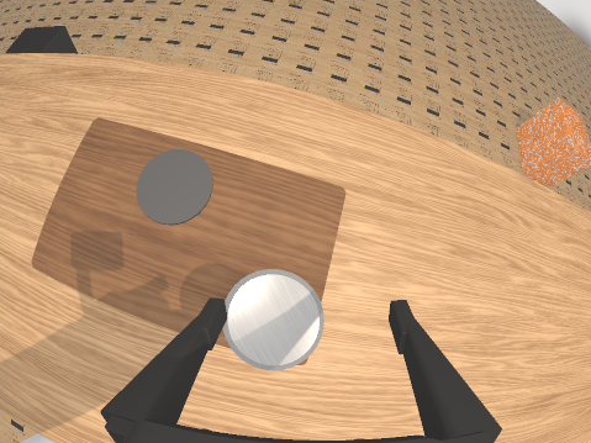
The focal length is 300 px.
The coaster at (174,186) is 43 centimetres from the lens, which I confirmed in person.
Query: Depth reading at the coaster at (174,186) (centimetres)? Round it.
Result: 43 centimetres.
